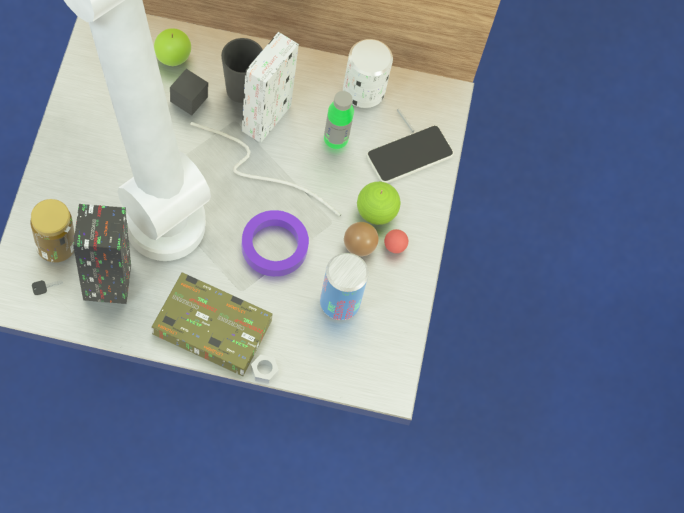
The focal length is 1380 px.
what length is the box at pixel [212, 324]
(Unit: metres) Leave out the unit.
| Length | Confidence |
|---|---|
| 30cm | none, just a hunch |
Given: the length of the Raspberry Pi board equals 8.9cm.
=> 0.17
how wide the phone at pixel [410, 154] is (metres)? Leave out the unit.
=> 0.07
